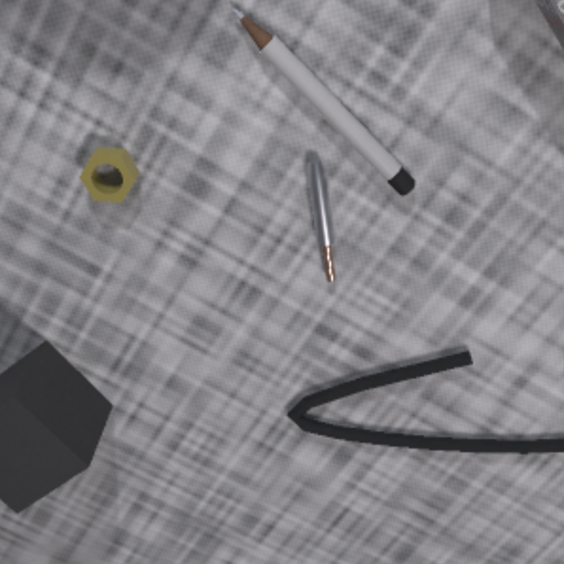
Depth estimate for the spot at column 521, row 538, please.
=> 40.4 cm.
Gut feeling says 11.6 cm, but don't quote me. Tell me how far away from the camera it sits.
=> 40.4 cm.
